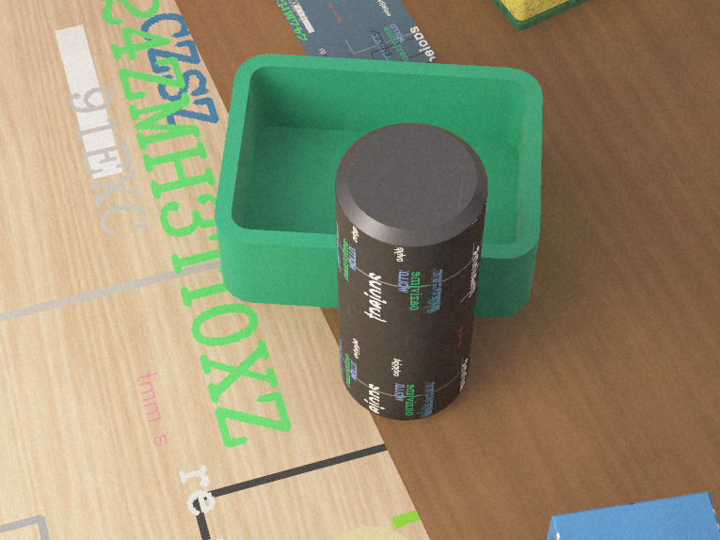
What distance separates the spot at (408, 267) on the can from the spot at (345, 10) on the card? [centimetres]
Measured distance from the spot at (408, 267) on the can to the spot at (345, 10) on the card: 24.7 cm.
24.7 cm

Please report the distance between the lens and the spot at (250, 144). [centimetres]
Approximately 71 cm

